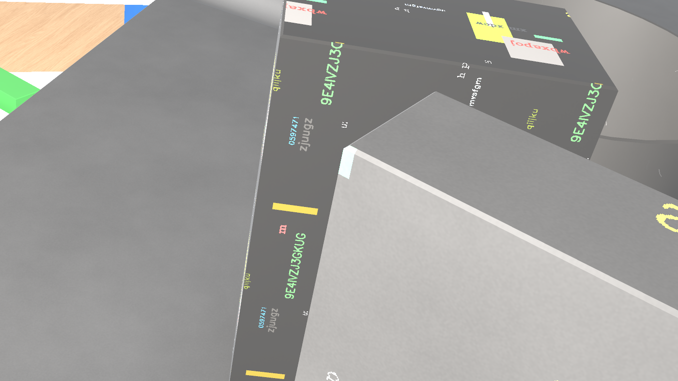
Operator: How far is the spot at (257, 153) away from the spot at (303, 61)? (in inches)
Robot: 11 inches
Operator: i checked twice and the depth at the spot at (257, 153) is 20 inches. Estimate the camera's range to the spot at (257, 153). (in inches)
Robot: 20 inches
